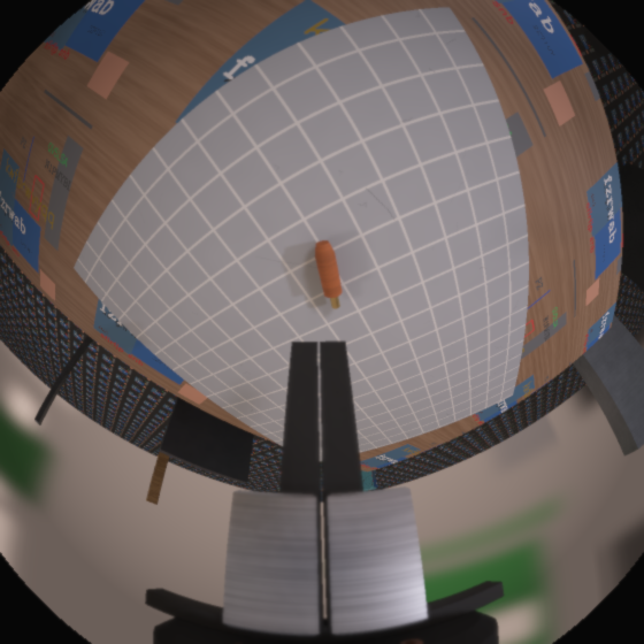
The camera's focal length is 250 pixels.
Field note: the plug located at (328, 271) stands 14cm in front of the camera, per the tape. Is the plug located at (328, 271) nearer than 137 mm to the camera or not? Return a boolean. False
